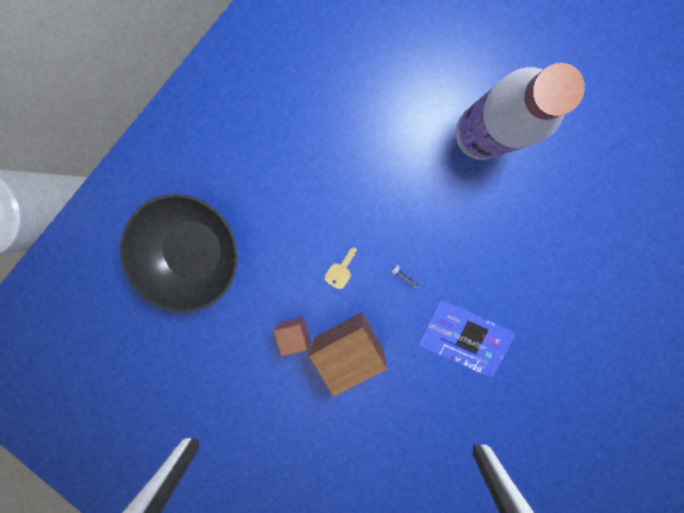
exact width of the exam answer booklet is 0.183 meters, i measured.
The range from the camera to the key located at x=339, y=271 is 0.398 meters.
